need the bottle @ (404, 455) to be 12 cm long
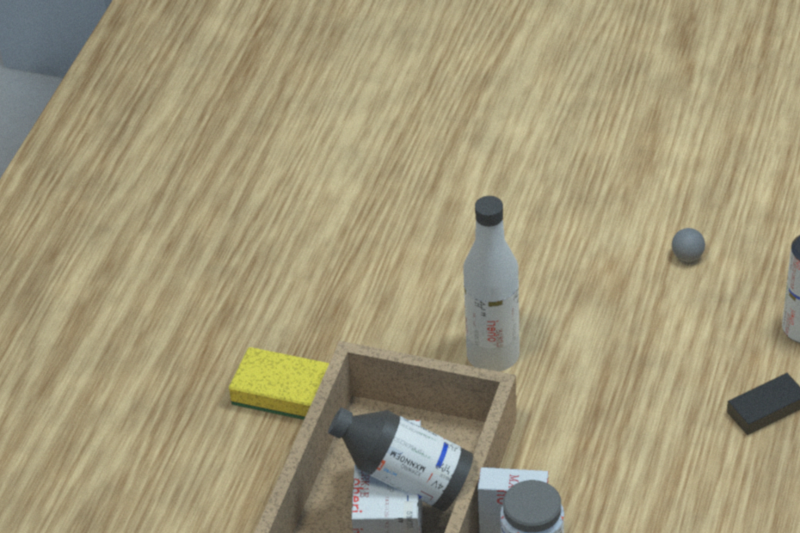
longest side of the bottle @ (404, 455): 15 cm.
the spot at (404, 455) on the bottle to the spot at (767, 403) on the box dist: 43 cm.
